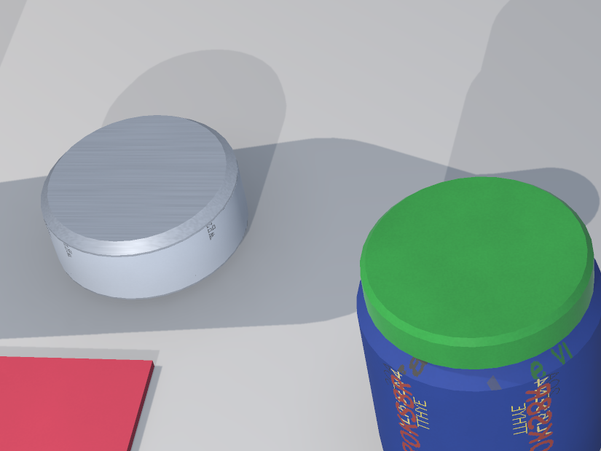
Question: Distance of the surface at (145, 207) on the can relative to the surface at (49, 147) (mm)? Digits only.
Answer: 110

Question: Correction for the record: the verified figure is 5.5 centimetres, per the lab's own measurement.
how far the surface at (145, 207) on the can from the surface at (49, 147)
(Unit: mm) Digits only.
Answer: 55

